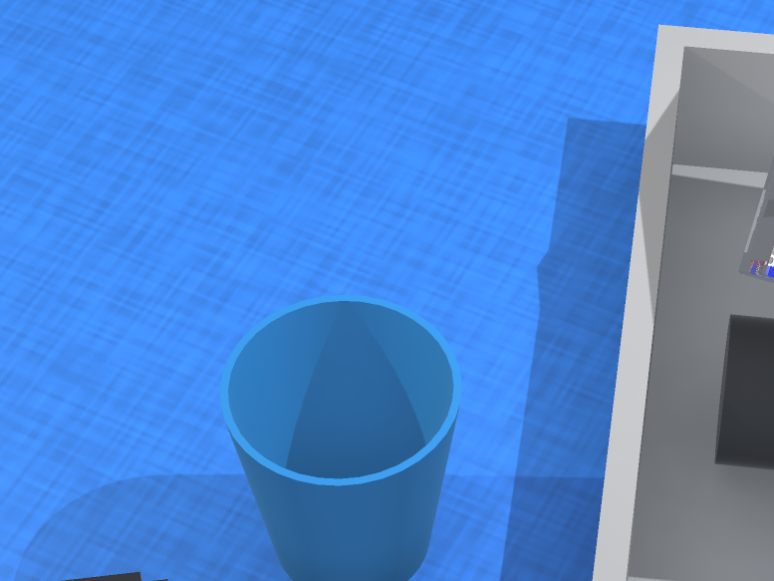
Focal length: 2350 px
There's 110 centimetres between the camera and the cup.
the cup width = 9.8 centimetres.
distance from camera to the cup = 110 centimetres.
